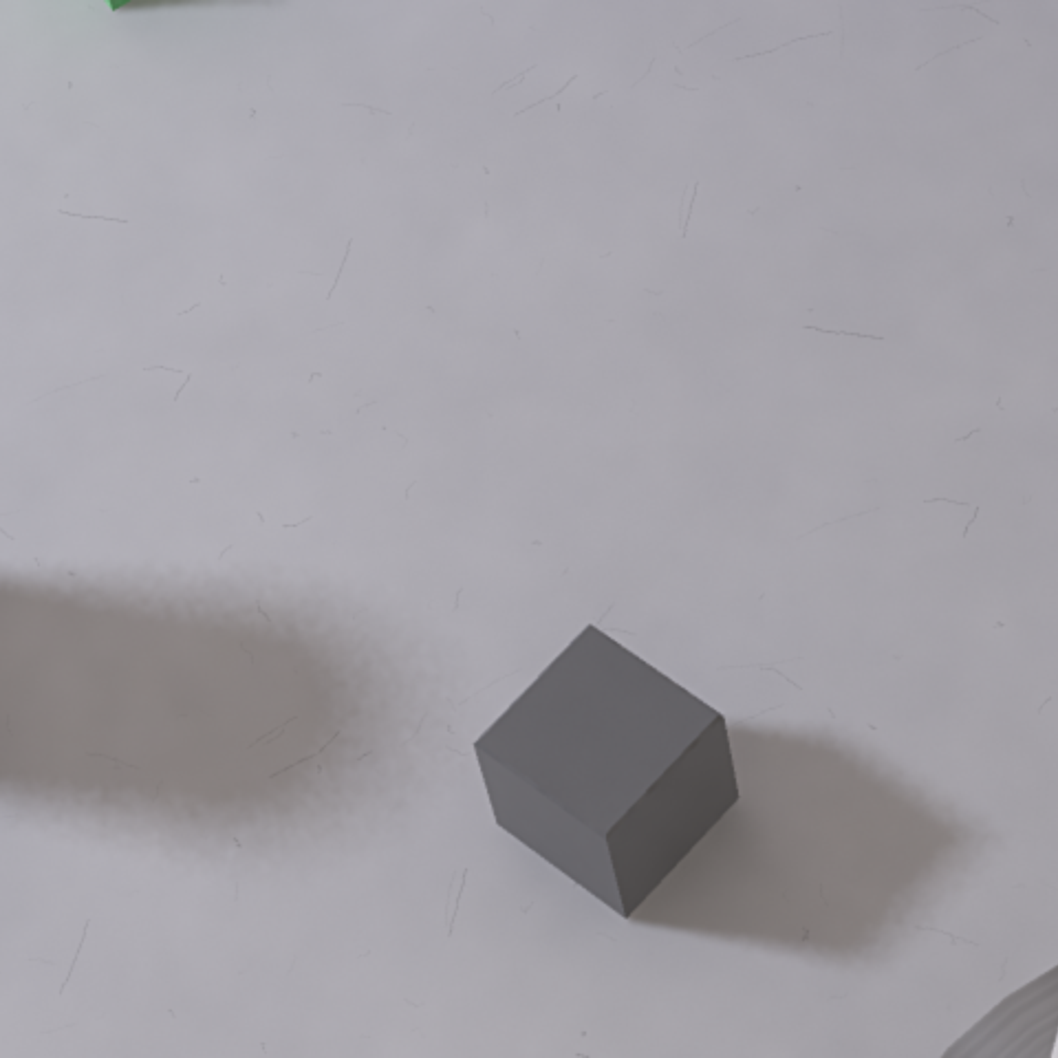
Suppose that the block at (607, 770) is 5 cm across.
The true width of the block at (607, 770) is 5 cm.
